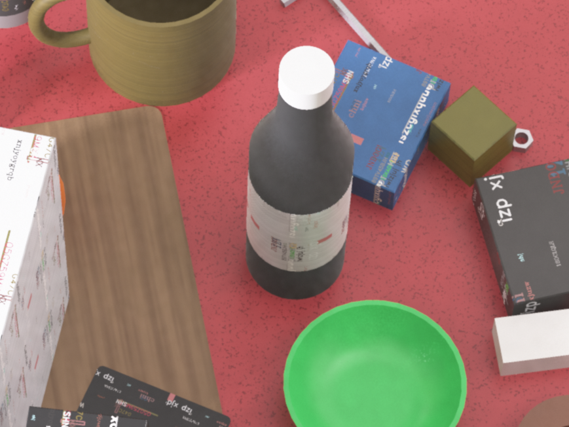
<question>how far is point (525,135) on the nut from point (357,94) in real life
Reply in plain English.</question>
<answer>roughly 0.11 metres</answer>
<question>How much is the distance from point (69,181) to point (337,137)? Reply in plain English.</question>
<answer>approx 0.23 metres</answer>
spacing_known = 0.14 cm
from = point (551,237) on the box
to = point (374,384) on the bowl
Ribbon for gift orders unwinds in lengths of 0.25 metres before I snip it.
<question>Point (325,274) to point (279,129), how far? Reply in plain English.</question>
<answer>Somewhere around 0.16 metres.</answer>
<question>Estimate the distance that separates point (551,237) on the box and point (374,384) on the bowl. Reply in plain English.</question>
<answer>It looks closer to 0.14 metres, so I'd double-check that 0.14 cm.</answer>
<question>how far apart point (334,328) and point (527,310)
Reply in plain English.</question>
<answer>Estimated: 0.12 metres.</answer>
